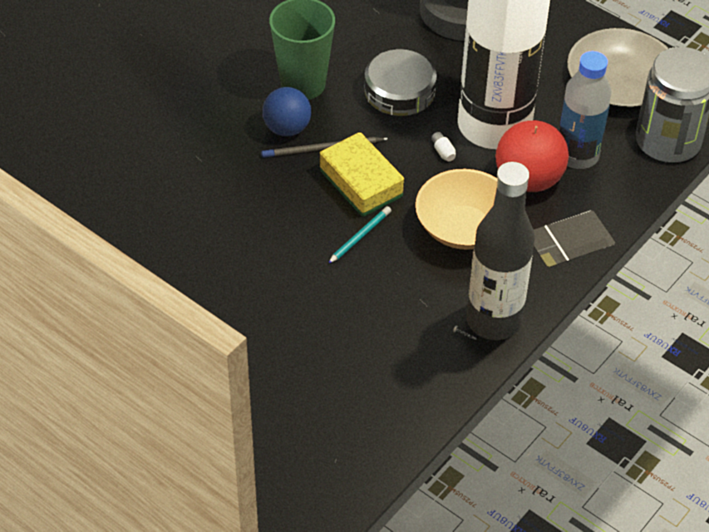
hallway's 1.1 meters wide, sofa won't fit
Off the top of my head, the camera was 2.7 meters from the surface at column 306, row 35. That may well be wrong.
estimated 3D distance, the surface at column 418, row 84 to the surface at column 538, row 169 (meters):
0.2
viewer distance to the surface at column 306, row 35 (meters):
2
